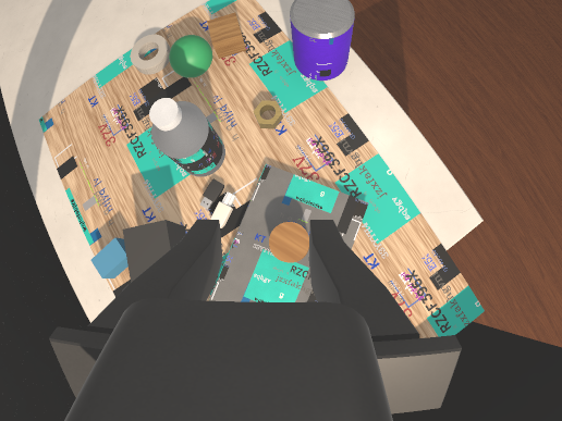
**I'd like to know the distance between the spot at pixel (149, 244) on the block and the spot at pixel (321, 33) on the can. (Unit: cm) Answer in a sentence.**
From the spot at pixel (149, 244) on the block to the spot at pixel (321, 33) on the can it is 30cm.

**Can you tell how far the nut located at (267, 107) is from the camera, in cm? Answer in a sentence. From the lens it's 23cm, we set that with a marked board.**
The range from the camera to the nut located at (267, 107) is 23cm.

